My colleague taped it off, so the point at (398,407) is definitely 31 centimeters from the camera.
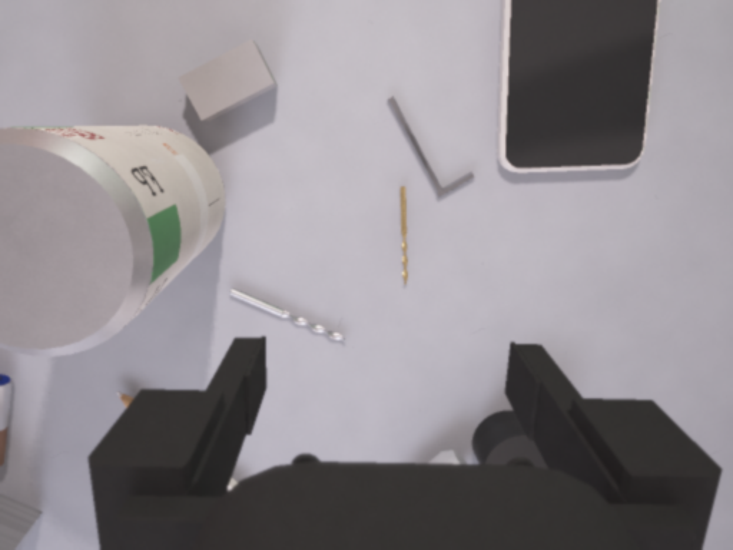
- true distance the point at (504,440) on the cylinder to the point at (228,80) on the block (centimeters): 22
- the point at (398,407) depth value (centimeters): 31
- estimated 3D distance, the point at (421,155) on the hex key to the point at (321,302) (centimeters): 9
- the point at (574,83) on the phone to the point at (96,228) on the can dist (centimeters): 22
